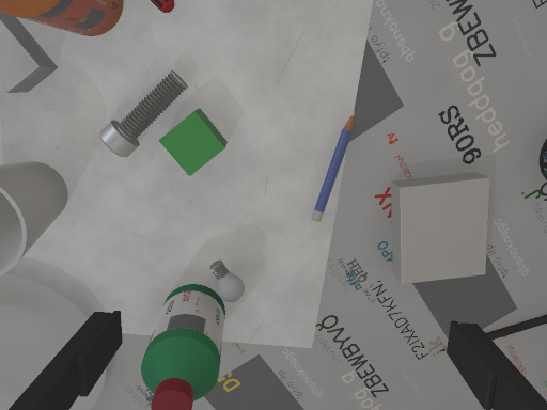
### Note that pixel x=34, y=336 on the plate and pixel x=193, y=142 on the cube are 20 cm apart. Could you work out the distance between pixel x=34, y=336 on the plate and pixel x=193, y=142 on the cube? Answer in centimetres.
It comes to 20 cm.

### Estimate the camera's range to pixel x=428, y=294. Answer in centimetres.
33 cm.

